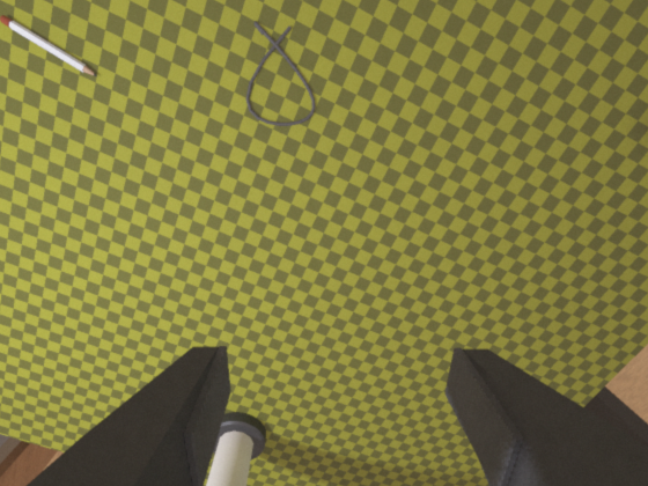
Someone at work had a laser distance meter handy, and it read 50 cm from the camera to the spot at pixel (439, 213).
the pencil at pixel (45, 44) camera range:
39 cm
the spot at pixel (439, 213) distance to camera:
50 cm
